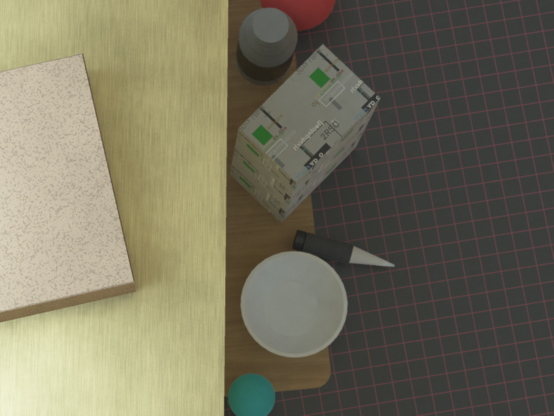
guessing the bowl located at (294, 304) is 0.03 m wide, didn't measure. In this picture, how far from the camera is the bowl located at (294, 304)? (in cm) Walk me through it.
Physical size ≈ 8.9 cm
Edge pixels: (241, 304), (346, 304)
Apparent size = 346 - 241 = 105 px
Focal length ≈ 1800 px
Distance = focal length * physical size / apparent size = 1800 * 8.9 / 105 = 152.6 cm
